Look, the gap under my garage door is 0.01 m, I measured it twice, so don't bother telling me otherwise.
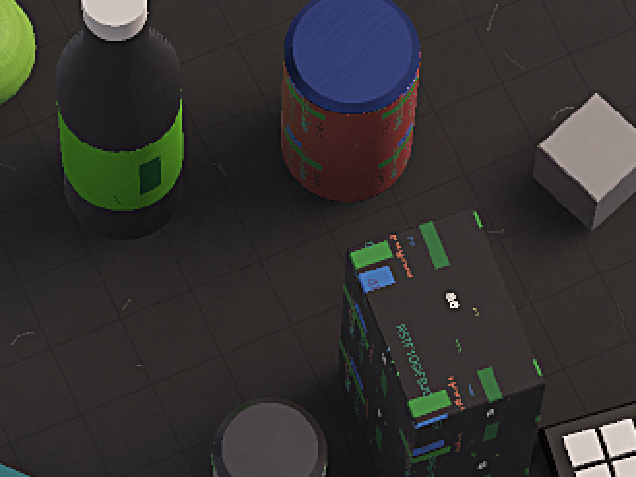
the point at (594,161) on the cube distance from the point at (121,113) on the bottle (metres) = 0.26
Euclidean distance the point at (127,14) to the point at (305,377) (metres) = 0.26
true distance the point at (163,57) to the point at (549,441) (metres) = 0.28
